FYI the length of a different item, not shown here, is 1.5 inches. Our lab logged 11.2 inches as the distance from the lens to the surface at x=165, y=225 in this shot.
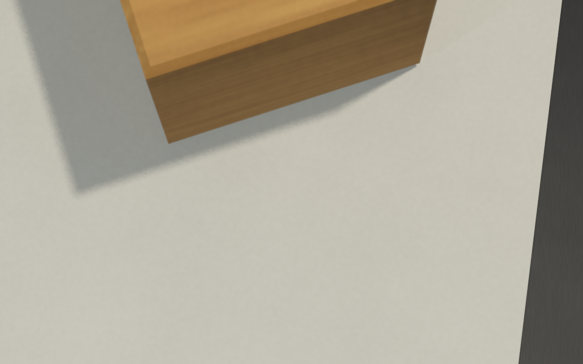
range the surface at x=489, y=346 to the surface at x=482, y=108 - 1.7 inches
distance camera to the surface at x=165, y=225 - 11.2 inches
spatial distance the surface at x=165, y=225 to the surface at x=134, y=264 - 0.3 inches
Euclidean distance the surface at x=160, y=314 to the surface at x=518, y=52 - 3.1 inches
